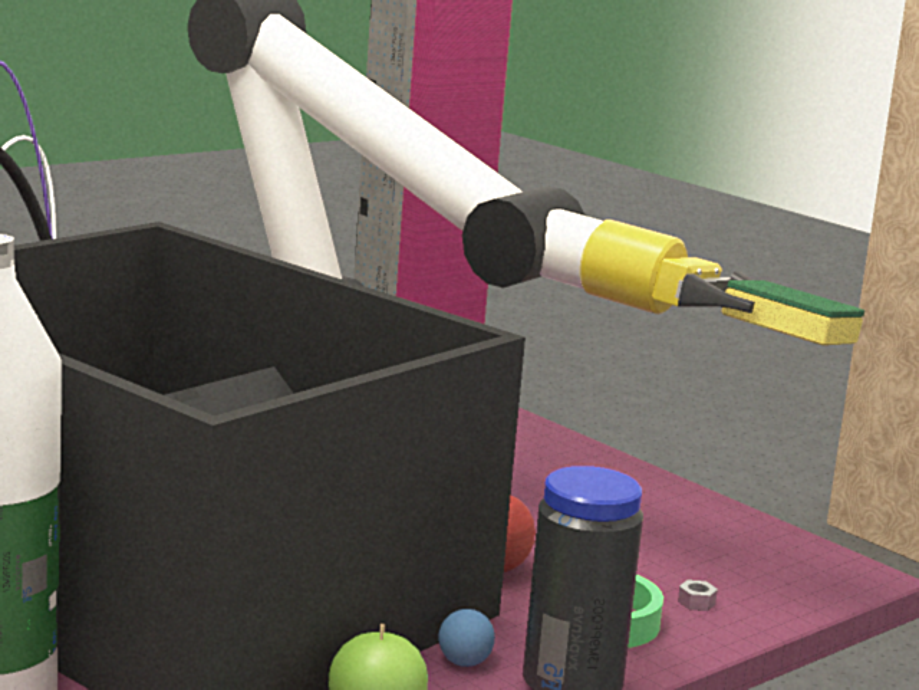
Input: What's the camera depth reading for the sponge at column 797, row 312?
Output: 135.3 centimetres
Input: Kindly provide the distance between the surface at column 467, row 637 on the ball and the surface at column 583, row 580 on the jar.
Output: 10.6 centimetres
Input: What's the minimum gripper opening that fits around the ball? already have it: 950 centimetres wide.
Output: That 950 centimetres doesn't fit this picture. I'd estimate 3.8 centimetres.
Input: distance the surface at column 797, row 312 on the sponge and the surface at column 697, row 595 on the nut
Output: 23.1 centimetres
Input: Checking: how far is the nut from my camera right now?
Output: 138 centimetres
